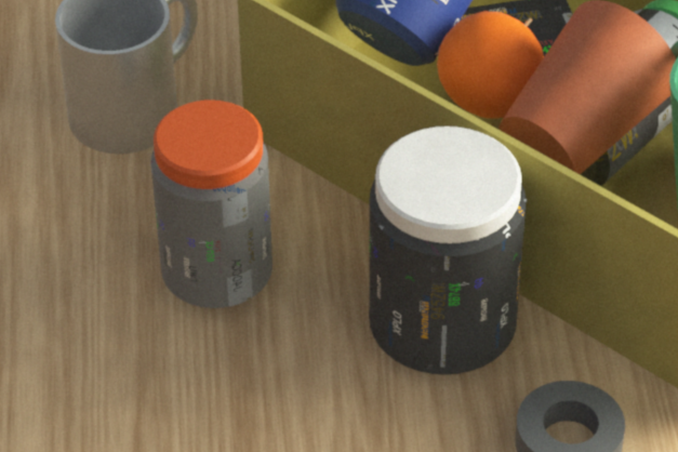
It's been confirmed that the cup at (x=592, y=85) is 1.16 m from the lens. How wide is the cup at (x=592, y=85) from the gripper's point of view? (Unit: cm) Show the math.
Depth ≈ 116.0 cm (your figure)
Endpoints: (545, 57), (641, 120)
Span in pixels = √((641 - 545)² + (120 - 57)²) = 115 px
Focal length ≈ 2240 px
True span = depth · span in pixels / focal length = 116.0 · 115 / 2240 = 6.0 cm
